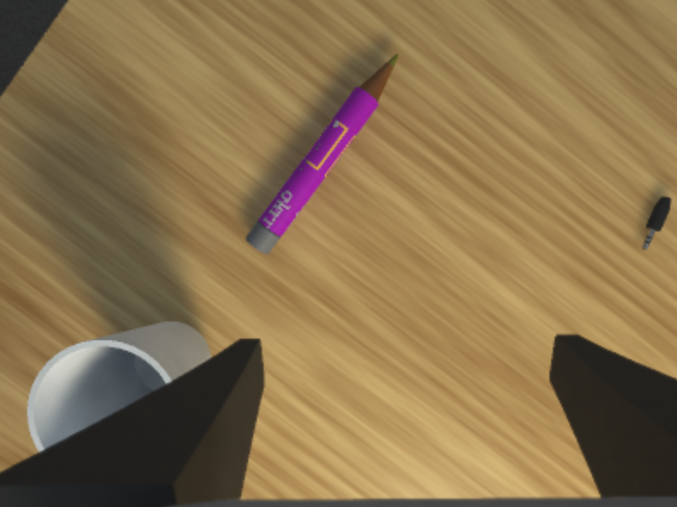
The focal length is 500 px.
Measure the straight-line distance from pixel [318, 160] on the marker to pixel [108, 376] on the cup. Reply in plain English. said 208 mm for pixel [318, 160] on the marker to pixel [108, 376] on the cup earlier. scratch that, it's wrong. The Euclidean distance from pixel [318, 160] on the marker to pixel [108, 376] on the cup measures 179 mm.
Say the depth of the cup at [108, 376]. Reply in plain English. The camera is separated from the cup at [108, 376] by 298 mm.
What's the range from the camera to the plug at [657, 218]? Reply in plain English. The plug at [657, 218] sits 307 mm from the camera.
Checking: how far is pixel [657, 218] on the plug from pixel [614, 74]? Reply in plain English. The vector from pixel [657, 218] on the plug to pixel [614, 74] has a length of 95 mm.
